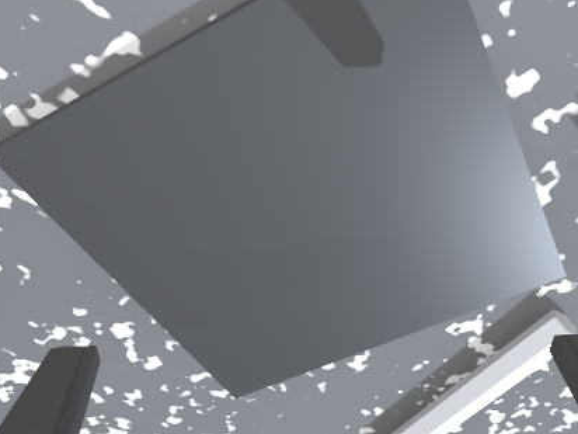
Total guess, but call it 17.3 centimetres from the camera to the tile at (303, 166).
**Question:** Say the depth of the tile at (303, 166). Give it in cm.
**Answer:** 12.7 centimetres

